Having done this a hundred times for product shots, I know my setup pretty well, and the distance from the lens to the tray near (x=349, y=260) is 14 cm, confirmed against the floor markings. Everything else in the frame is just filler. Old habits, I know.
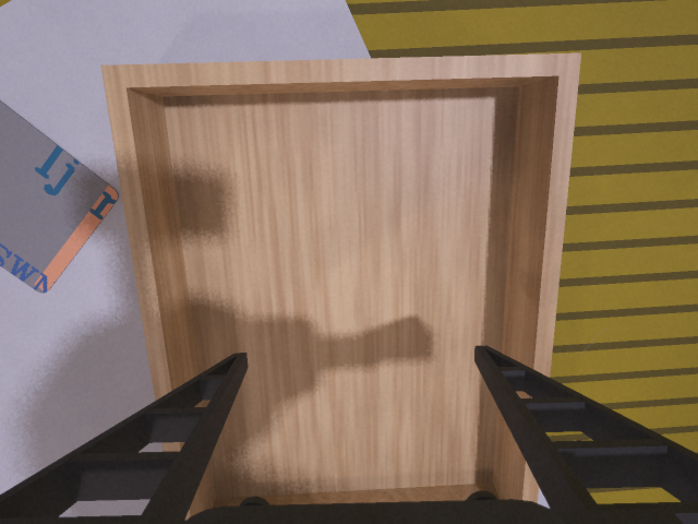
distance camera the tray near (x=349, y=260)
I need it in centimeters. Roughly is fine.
14
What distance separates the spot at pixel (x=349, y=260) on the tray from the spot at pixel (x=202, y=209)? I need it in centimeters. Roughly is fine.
5
